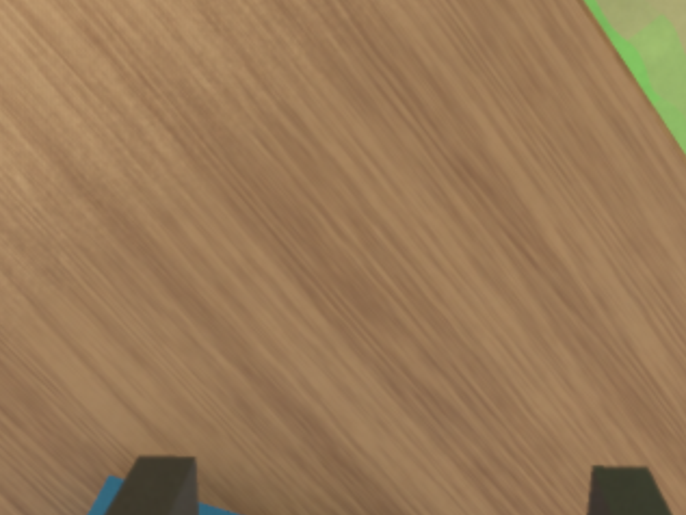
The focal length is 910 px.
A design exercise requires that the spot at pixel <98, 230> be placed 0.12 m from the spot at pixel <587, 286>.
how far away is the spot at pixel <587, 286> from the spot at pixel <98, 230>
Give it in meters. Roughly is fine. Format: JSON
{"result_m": 0.13}
